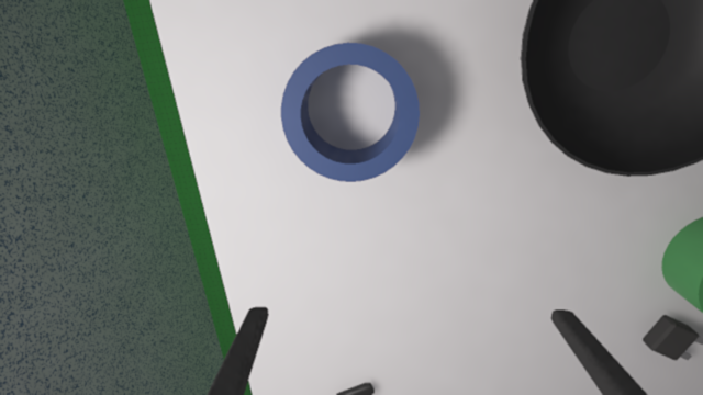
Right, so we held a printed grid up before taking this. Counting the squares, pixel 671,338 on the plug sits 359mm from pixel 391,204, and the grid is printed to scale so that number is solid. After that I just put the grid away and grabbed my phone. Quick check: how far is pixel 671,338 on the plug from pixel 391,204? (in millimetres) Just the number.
359

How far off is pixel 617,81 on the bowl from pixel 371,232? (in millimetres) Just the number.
284

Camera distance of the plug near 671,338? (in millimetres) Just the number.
482

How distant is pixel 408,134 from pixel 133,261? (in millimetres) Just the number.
888

